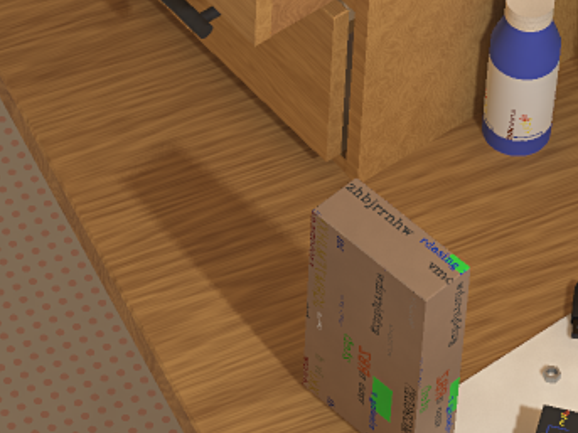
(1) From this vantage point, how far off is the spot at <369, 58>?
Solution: Approximately 2.53 metres
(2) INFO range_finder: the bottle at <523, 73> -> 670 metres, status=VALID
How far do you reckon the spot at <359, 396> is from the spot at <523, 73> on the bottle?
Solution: Approximately 0.25 metres
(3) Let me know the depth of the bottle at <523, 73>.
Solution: Roughly 2.58 metres. The 670 metres figure must have the wrong number or unit.
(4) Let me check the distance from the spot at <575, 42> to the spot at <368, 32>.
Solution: Approximately 0.22 metres
